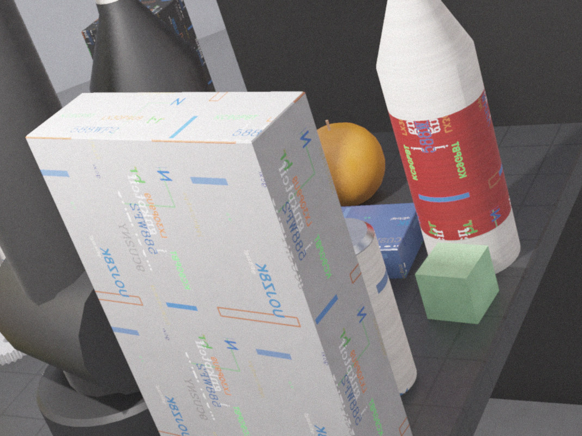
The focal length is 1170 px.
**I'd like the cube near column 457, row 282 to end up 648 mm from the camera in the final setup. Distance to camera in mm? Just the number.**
882

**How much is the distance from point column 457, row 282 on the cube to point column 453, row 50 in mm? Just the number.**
174

